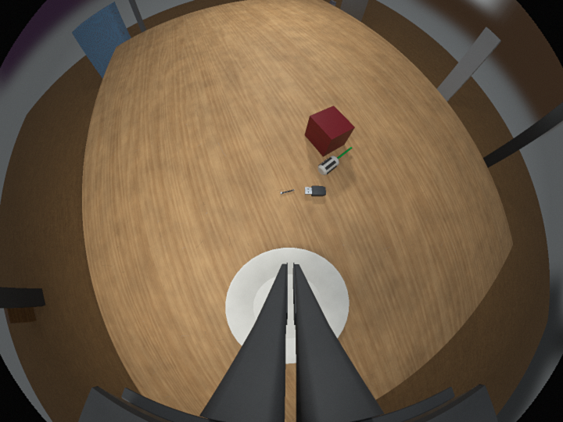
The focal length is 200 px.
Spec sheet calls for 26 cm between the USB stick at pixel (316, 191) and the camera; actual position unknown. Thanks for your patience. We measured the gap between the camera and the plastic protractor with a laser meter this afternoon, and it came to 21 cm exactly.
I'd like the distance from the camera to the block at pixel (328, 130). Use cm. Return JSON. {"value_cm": 30.6}
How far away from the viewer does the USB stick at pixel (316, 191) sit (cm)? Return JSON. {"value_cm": 32.9}
